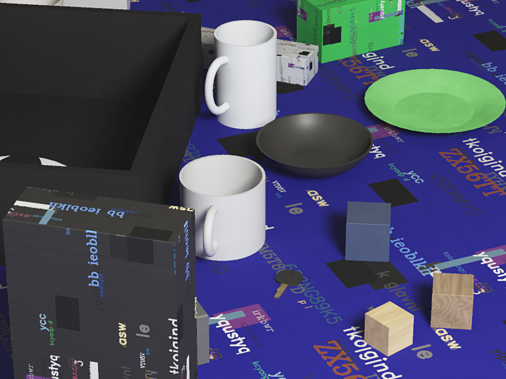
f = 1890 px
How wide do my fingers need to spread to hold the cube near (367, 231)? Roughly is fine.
About 5 centimeters.
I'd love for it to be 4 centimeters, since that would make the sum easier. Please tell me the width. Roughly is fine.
About 5 centimeters.
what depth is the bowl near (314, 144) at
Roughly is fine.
About 221 centimeters.
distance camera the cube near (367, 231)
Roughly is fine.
About 198 centimeters.
